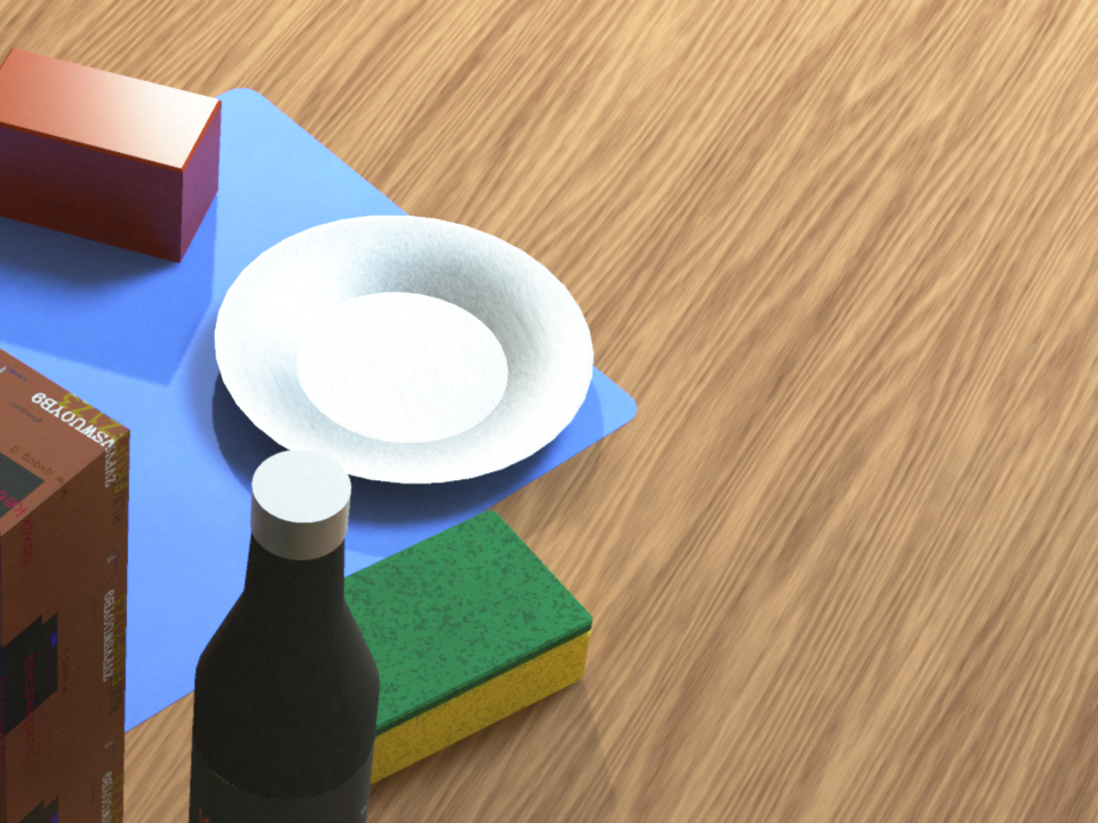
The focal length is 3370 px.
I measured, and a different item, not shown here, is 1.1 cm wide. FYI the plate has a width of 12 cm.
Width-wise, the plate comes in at 12 cm.
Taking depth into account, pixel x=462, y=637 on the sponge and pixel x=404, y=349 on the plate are 14.4 cm apart.
